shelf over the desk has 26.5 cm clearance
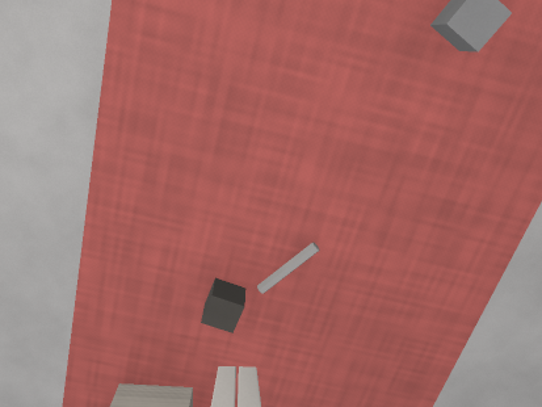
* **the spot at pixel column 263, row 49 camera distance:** 23.6 cm
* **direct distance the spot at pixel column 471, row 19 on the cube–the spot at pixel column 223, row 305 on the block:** 20.3 cm
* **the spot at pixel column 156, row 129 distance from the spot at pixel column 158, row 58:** 3.9 cm
